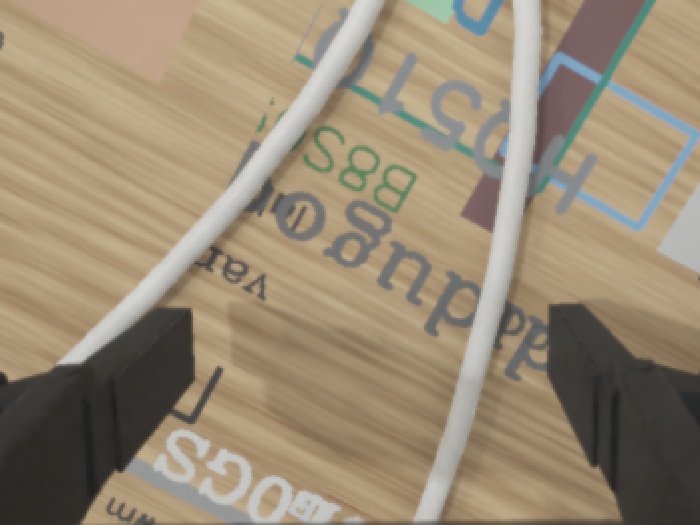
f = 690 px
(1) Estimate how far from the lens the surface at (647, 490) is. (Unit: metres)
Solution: 0.09m.
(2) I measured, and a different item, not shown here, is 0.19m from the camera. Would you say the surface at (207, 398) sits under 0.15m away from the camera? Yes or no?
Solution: No.
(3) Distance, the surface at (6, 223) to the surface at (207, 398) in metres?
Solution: 0.06m.
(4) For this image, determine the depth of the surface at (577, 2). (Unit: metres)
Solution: 0.15m.
